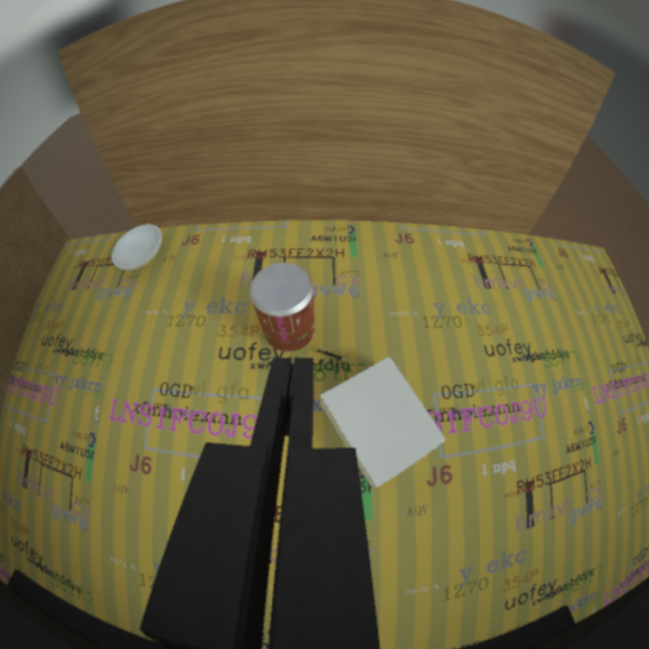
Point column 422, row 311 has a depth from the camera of 17.9 in.
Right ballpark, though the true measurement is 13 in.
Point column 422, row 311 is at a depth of 13 in.
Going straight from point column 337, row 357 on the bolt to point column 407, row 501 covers 6.1 in.
